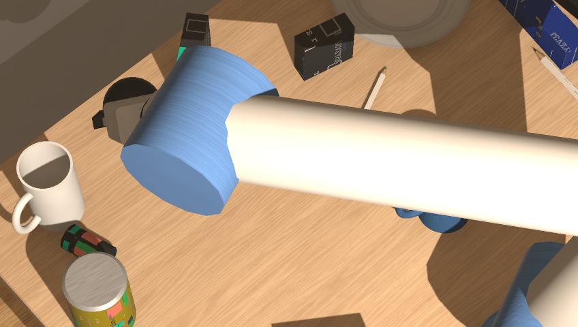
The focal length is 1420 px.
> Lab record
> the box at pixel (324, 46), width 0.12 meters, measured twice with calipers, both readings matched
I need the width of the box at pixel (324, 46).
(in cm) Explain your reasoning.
True span = 12.0 cm (given)
So the width is 12.0 cm.
